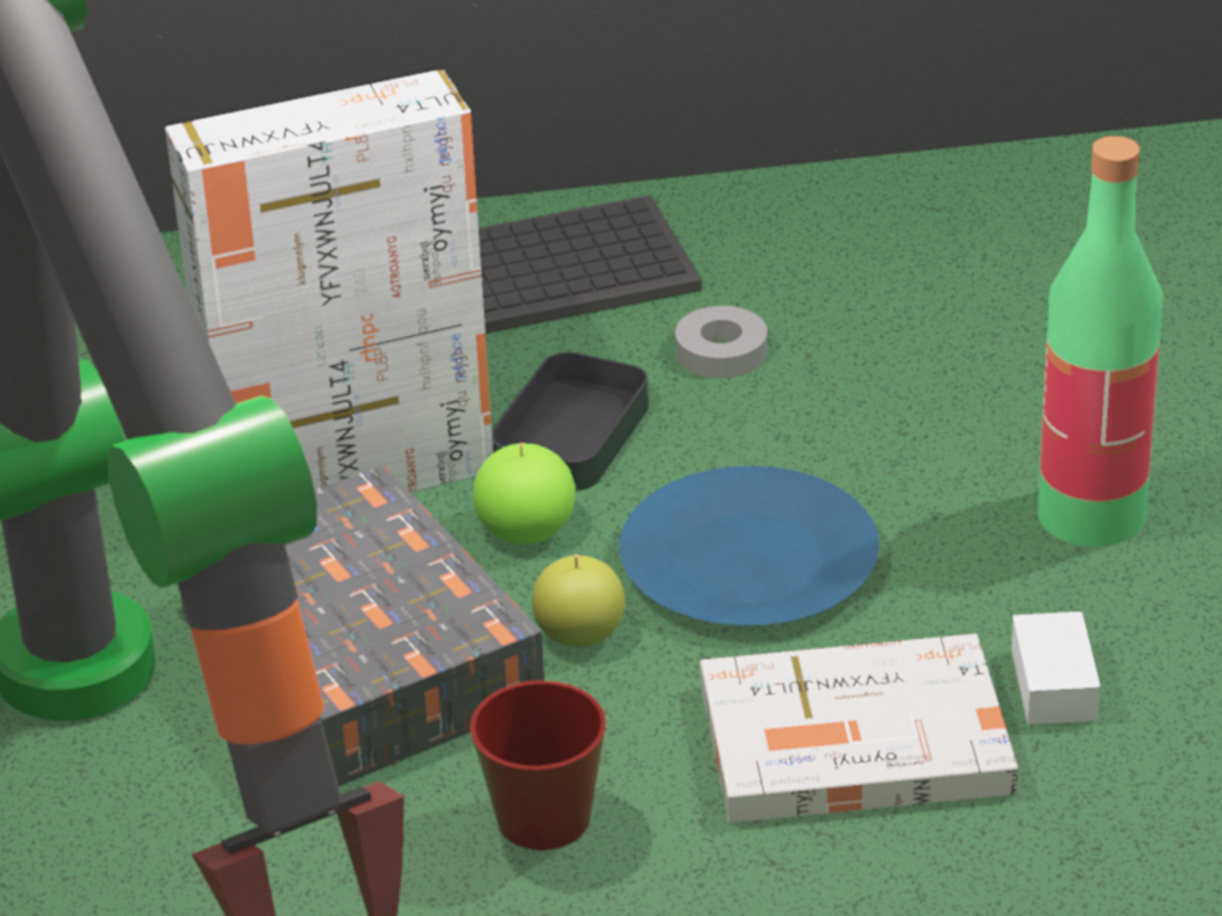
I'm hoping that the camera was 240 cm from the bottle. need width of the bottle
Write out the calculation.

Depth ≈ 231.8 cm
Edges: (1048, 338), (1159, 344)
Apparent size = √((1159 − 1048)² + (344 − 338)²) = 111 px
Focal length ≈ 3430 px
Physical size = depth × apparent size ÷ focal length = 231.8 × 111 ÷ 3430 = 7.5 cm
